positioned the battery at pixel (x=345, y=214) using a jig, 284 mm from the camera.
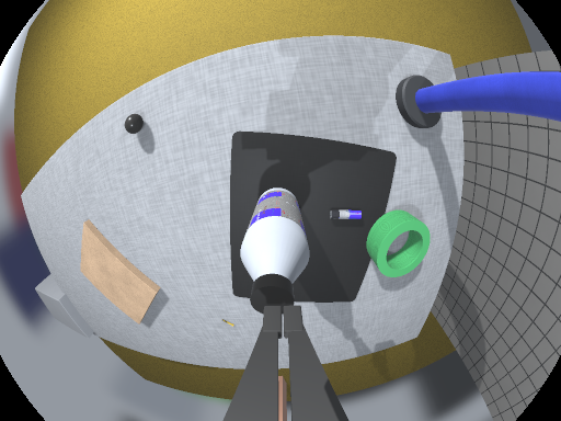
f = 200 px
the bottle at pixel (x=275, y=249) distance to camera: 146 mm
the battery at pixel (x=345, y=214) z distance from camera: 284 mm
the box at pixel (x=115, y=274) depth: 338 mm
